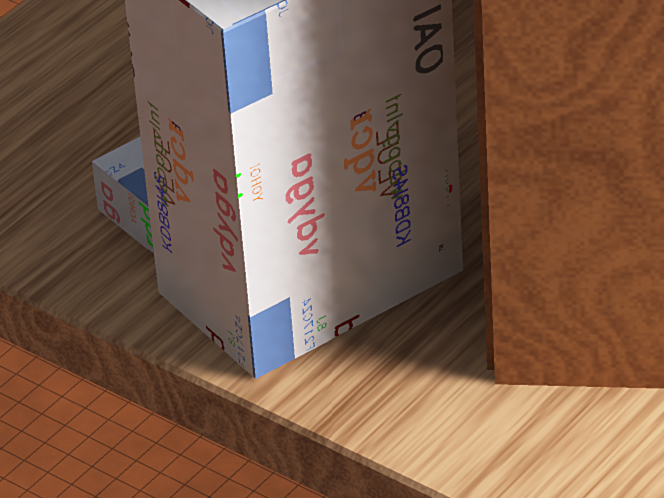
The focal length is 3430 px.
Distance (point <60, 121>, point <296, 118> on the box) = 21.4 cm
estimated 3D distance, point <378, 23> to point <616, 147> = 9.8 cm
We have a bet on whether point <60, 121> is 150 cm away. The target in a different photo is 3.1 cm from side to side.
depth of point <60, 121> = 141.3 cm
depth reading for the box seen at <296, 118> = 122.4 cm
